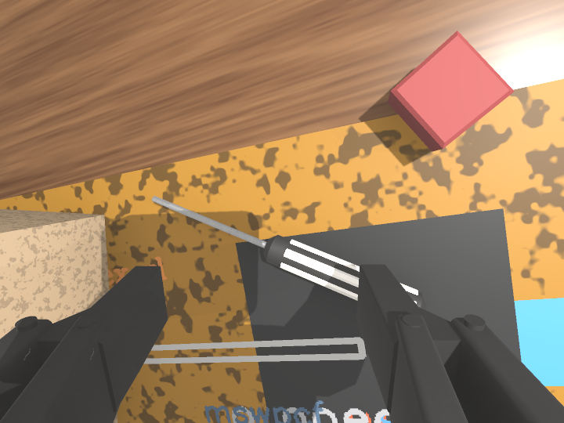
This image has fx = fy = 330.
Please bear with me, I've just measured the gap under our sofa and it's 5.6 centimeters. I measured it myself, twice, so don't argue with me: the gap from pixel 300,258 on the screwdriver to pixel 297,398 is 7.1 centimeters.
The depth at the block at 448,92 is 10 centimeters.
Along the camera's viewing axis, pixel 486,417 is 6.3 centimeters out.
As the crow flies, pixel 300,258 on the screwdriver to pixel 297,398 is 7.1 centimeters.
